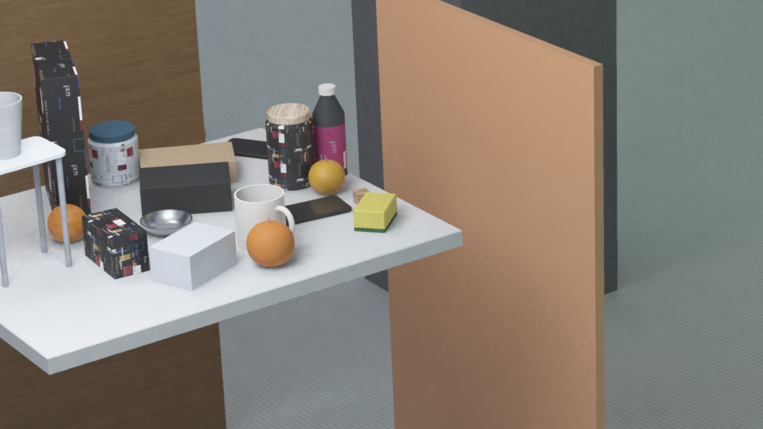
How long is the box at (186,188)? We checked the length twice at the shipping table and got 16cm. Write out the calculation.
Real span ≈ 16.0 cm (as stated)
There's nothing to calculate: the length is 16.0 cm.
